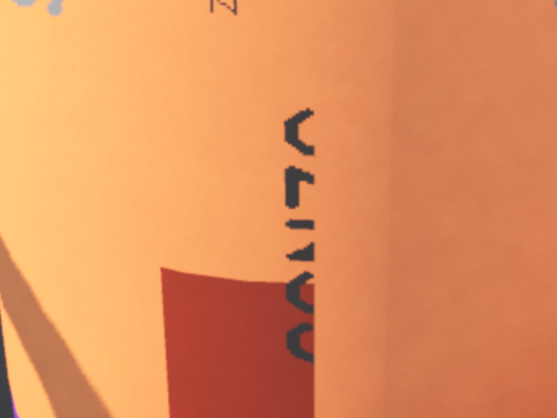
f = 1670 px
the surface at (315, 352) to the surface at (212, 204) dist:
2 cm.
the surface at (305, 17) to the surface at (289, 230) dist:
2.3 cm.
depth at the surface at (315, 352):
16.9 cm.
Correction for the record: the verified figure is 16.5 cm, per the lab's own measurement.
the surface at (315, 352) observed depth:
16.5 cm.
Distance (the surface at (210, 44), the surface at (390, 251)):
2.7 cm.
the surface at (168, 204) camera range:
15.9 cm.
